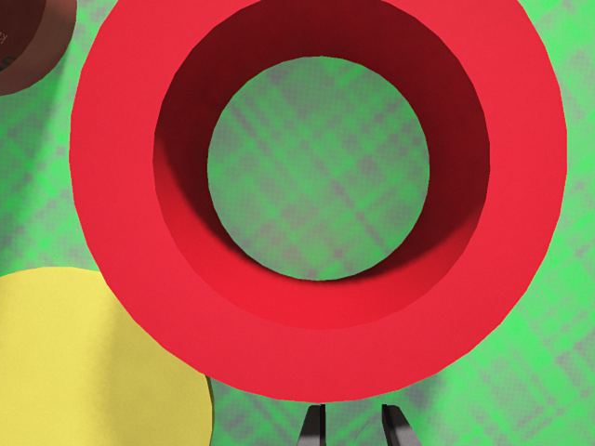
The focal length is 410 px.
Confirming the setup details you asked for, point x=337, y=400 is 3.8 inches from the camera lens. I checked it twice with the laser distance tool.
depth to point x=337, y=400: 3.8 inches
